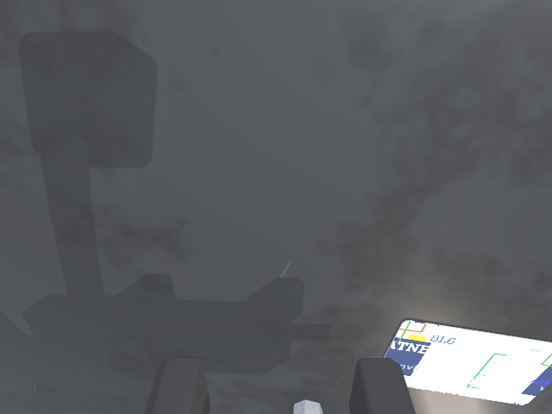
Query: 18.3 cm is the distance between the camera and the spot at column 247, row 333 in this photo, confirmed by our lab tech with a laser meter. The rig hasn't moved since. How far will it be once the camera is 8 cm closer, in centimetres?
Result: 10.3
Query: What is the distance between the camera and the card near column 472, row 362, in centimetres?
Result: 17.8
